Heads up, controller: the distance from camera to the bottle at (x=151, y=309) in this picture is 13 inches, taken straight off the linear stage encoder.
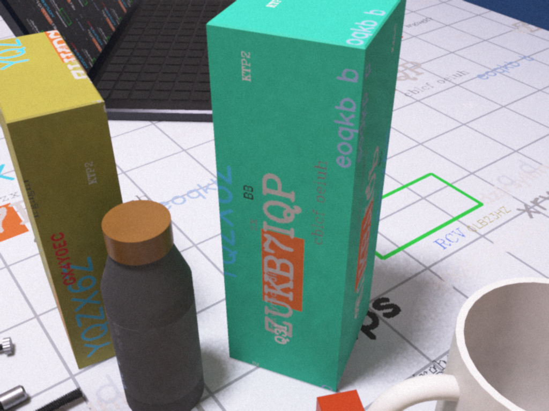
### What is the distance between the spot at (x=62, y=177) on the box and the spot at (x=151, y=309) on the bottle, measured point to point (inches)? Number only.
3.3

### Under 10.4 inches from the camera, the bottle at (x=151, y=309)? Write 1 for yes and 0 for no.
0

